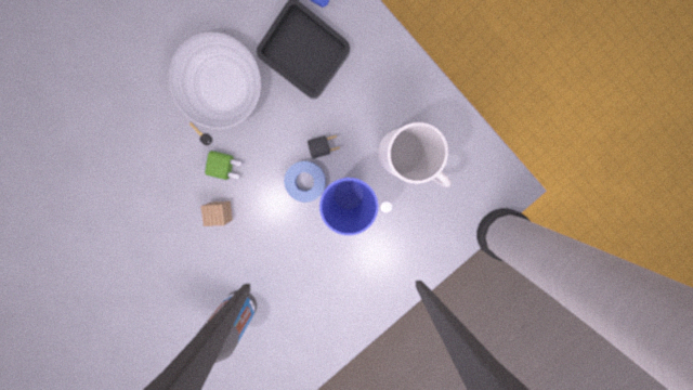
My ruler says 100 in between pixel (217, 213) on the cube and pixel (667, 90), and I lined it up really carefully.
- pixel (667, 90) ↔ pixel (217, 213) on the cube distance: 100 in
